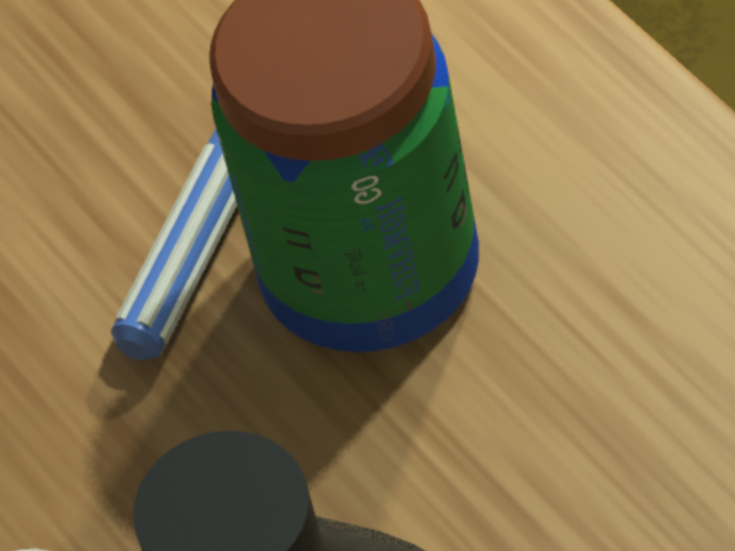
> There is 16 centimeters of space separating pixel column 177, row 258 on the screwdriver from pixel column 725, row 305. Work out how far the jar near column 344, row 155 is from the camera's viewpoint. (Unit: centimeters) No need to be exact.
91 centimeters
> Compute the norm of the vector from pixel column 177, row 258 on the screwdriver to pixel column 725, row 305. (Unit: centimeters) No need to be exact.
16 centimeters
